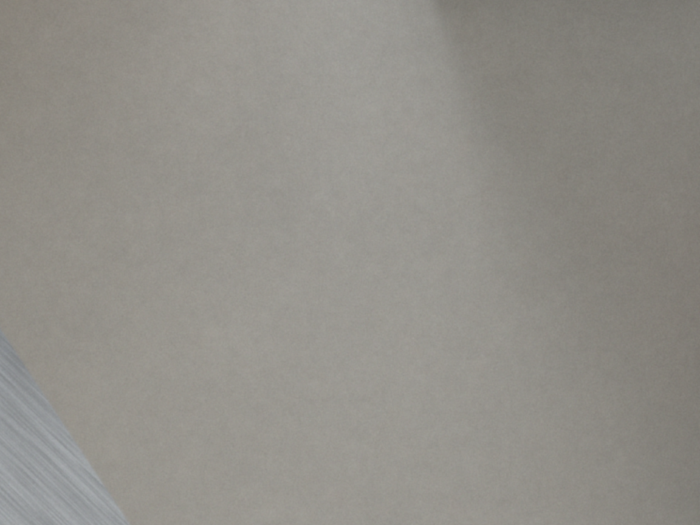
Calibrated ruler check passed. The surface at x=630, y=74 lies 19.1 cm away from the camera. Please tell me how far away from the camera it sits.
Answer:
19.1 cm
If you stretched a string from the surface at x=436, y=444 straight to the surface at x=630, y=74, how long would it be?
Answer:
8 cm
